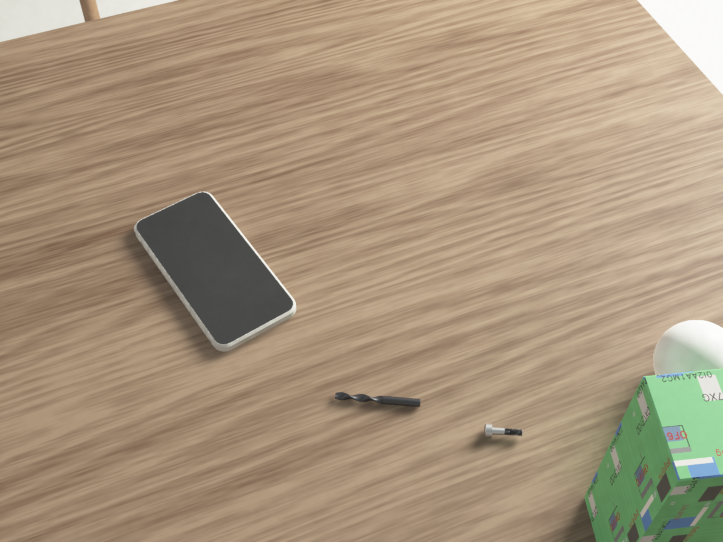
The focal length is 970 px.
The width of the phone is 6.9cm.
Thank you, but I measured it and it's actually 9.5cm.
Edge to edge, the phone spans 9.5cm.
